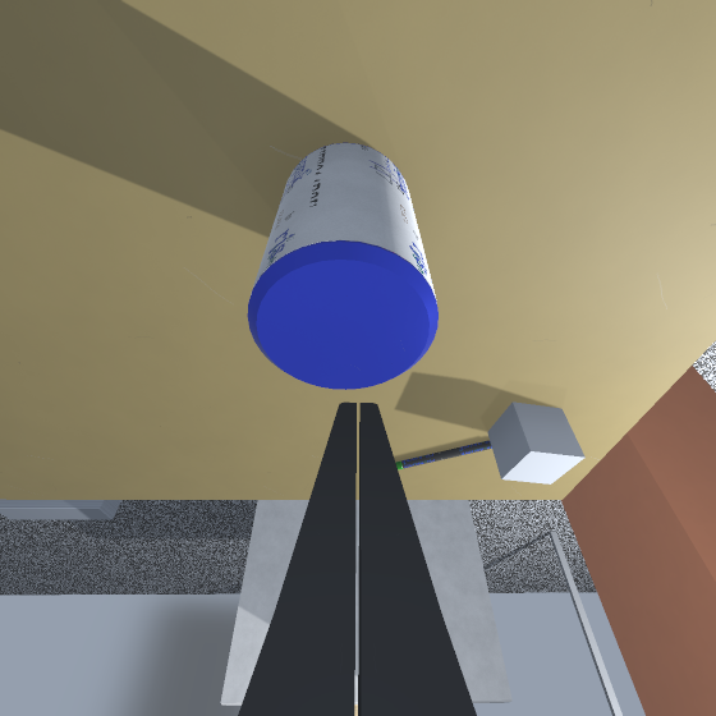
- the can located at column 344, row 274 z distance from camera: 12.5 cm
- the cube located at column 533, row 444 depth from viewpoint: 32.5 cm
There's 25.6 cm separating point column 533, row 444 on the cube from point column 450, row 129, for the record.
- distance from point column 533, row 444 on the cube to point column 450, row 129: 25.6 cm
